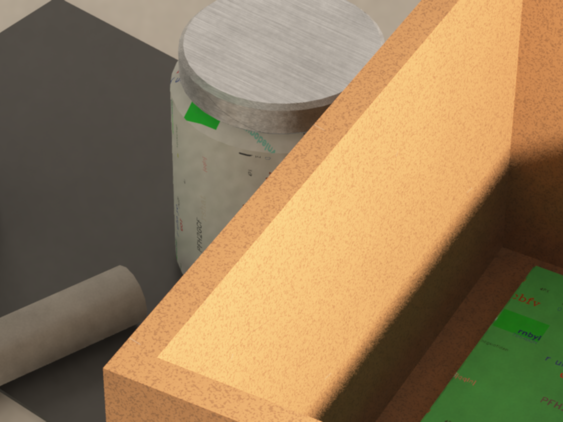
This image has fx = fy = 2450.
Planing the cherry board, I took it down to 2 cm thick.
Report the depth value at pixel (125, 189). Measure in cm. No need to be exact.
roughly 107 cm
